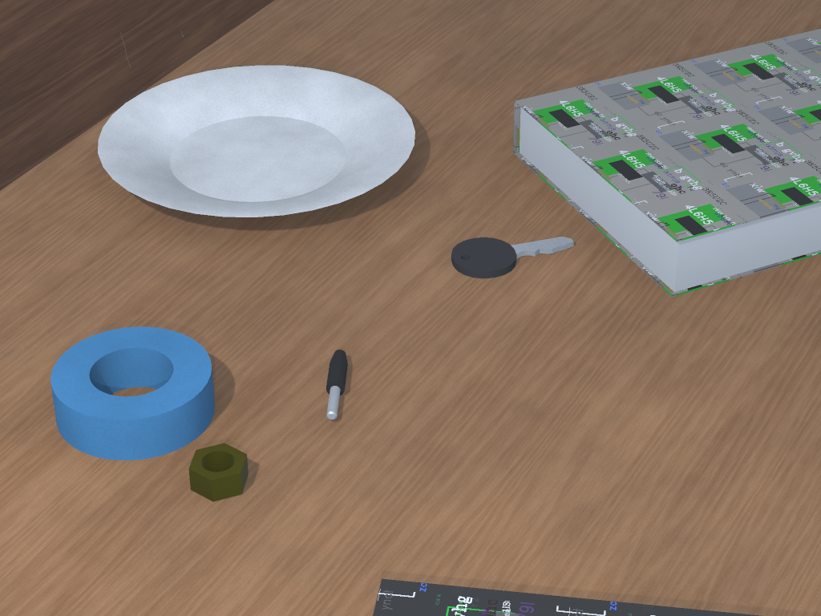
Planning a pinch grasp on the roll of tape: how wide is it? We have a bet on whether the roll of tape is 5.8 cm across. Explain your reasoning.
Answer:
Distance ≈ 71.5 cm
Edges: (54, 402), (212, 384)
Span in pixels = sqrt((212 - 54)^2 + (402 - 384)^2) = 159 px
Focal length ≈ 1890 px
Real span = distance * span in pixels / focal length = 71.5 * 159 / 1890 = 6.0 cm
